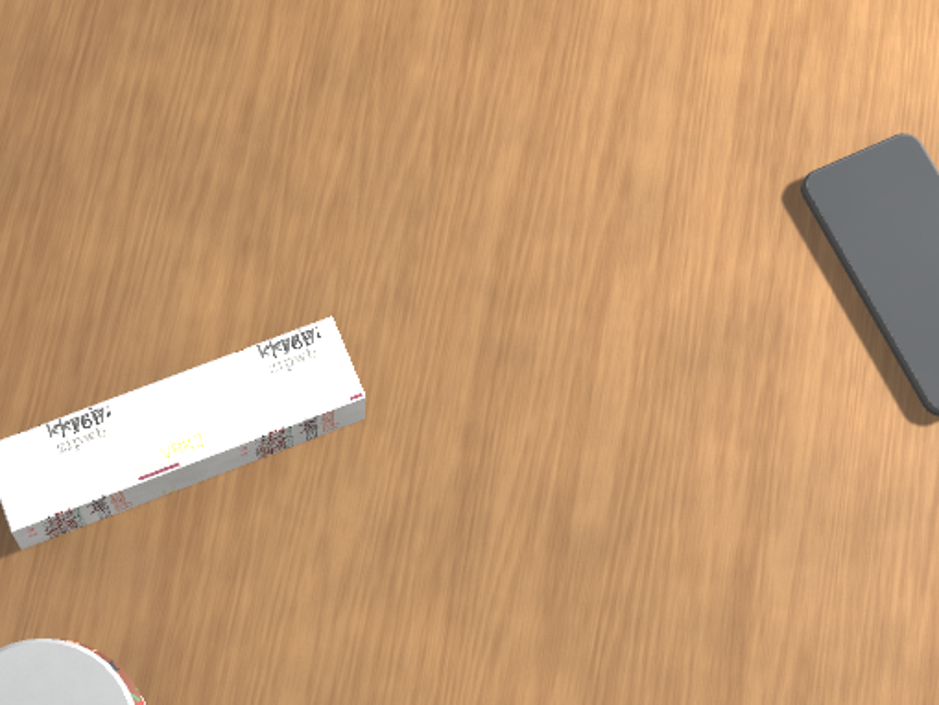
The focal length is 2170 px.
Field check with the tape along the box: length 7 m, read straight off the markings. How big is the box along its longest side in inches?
Roughly 7 in. The 7 m figure must have the wrong number or unit.
